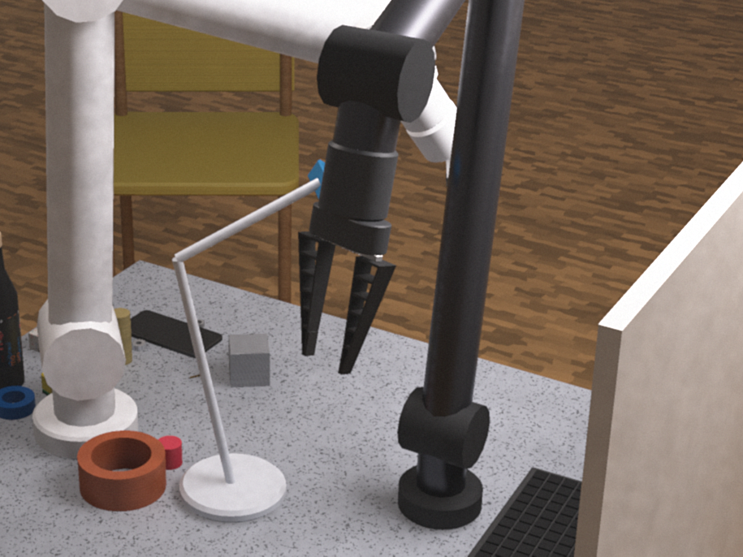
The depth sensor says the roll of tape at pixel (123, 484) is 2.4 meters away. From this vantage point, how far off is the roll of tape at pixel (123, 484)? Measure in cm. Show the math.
Distance from the camera = 240.0 cm (given)
There's nothing to calculate: the depth is 240.0 cm.
